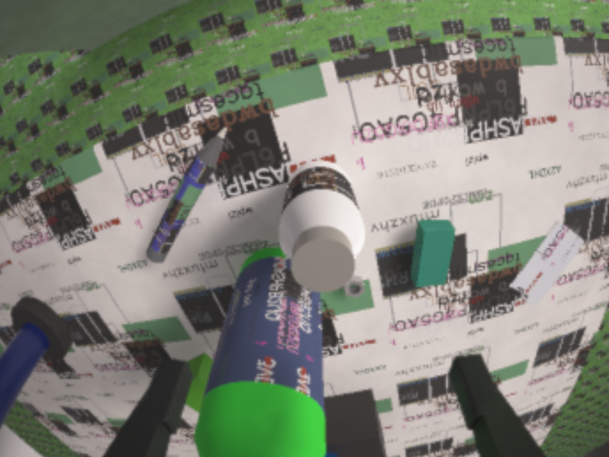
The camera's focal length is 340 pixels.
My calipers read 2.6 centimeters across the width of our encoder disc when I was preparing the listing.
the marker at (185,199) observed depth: 22.8 centimeters
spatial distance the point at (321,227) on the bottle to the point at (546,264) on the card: 25.1 centimeters
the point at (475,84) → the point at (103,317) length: 40 centimeters
